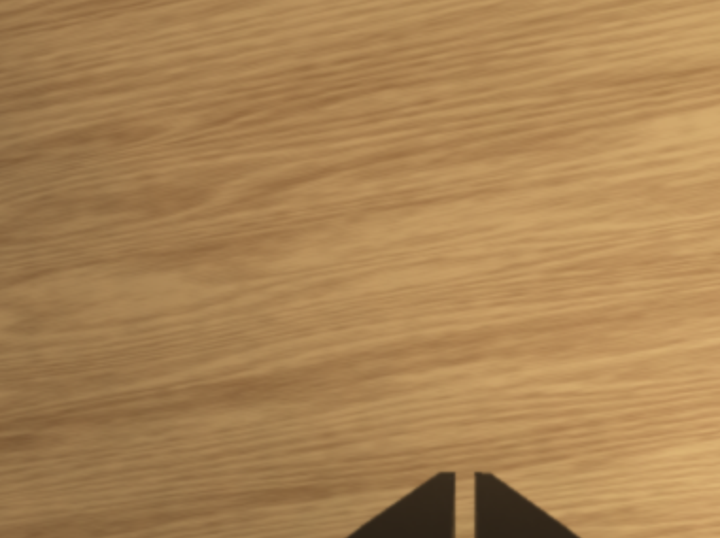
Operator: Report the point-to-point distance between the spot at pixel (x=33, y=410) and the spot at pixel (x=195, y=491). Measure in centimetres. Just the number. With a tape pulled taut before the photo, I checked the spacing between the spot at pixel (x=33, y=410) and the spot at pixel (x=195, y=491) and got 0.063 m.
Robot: 6.3
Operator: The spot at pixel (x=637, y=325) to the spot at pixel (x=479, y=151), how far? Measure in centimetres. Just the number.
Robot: 7.5
